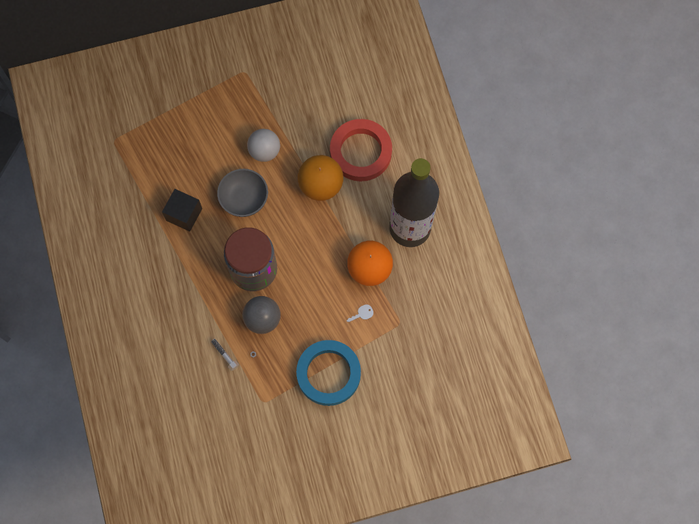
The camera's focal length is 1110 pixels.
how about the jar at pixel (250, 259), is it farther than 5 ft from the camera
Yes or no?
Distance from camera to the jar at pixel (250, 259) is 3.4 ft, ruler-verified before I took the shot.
no
